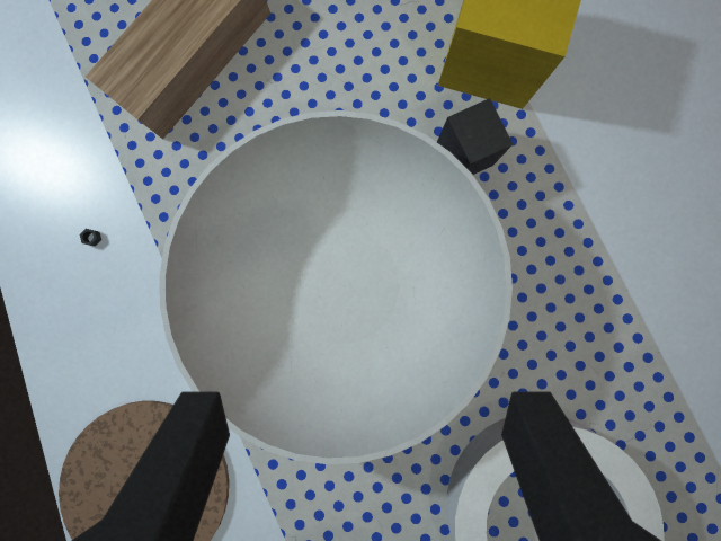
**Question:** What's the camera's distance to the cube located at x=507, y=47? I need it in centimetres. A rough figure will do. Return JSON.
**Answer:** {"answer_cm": 20}

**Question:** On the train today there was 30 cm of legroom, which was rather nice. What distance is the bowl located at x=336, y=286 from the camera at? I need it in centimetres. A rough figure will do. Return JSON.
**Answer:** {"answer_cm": 24}

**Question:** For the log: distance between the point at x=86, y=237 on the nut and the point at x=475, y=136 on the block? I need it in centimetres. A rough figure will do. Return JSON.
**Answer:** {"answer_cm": 24}

